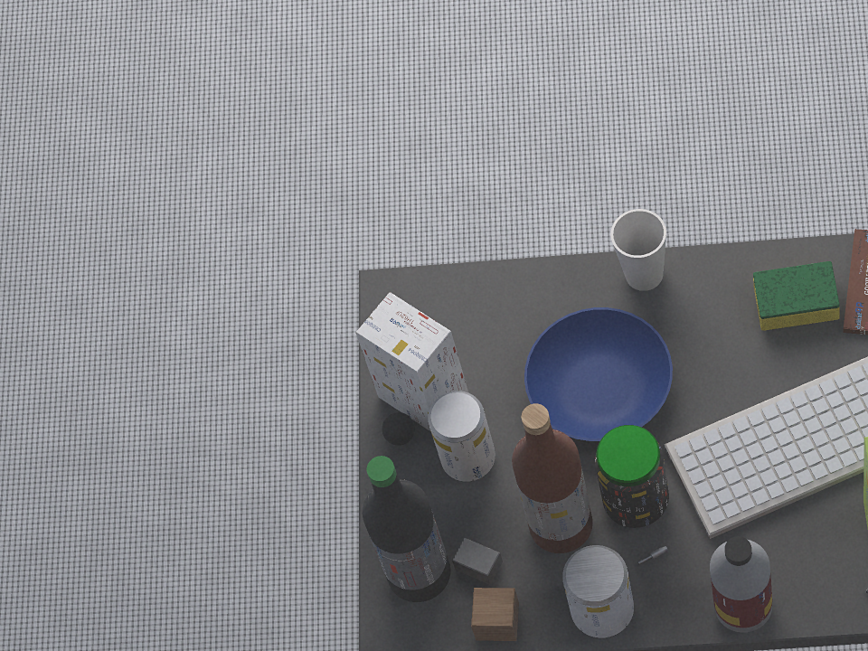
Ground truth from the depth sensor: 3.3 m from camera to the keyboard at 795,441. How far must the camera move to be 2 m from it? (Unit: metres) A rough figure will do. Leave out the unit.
1.3
